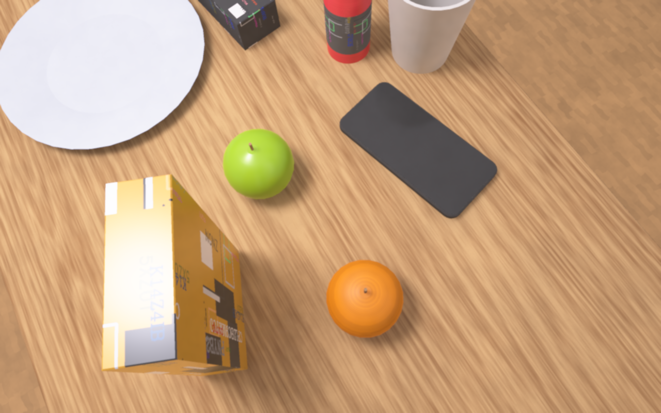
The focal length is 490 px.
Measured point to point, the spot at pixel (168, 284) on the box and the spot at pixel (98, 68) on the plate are 35.7 cm apart.
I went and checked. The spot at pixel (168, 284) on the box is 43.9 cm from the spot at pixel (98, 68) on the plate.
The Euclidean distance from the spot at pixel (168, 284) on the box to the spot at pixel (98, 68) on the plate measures 43.9 cm.
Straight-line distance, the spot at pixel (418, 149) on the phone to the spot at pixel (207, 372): 33.1 cm.
